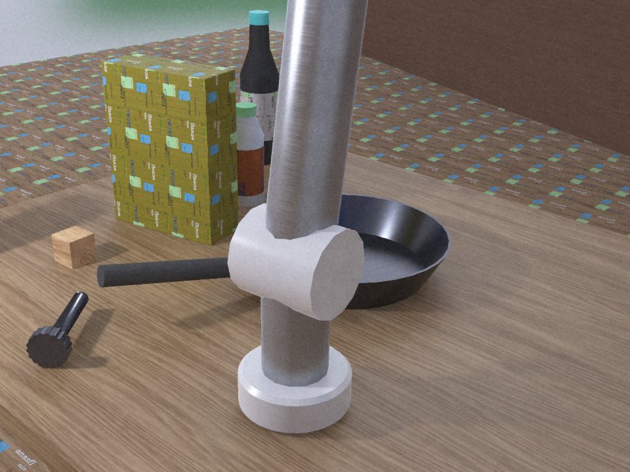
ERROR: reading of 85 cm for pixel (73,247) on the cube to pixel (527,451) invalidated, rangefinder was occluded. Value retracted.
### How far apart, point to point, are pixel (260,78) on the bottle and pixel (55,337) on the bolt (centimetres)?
~59 cm

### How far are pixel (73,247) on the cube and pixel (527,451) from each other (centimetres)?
~54 cm

